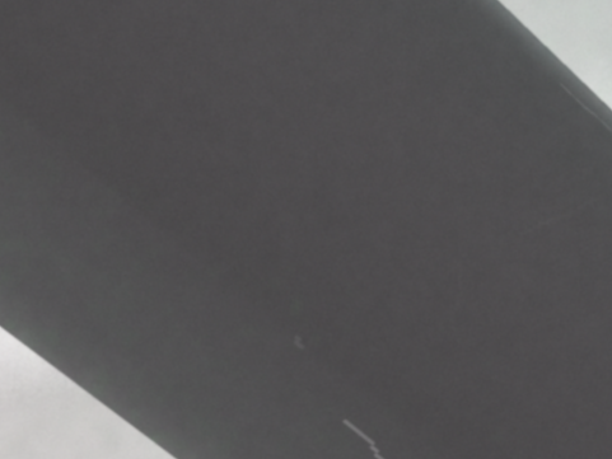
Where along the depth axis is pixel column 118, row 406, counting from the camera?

5.8 inches.

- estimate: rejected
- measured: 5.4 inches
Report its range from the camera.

5.4 inches.

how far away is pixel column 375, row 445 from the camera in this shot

5.1 inches.

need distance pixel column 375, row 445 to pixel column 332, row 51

1.2 inches.

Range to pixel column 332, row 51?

4.8 inches.

